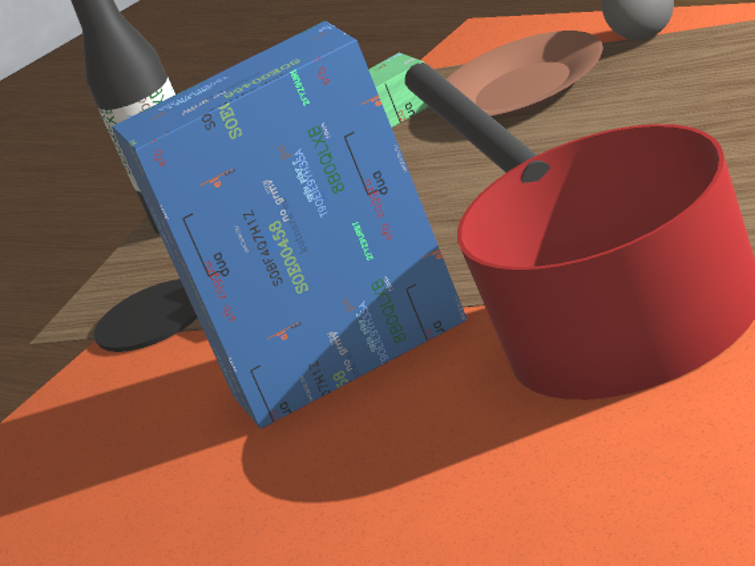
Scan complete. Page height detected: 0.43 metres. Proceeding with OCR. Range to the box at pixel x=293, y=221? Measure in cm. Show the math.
Actual span ≈ 16.1 cm
Edge pixels: (180, 275), (409, 172)
Span in pixels = √((409 − 180)² + (275 − 172)²) = 251 px
Focal length ≈ 2330 px
Distance from the camera = focal length × actual span ÷ span in pixels = 2330 × 16.1 ÷ 251 = 149.5 cm
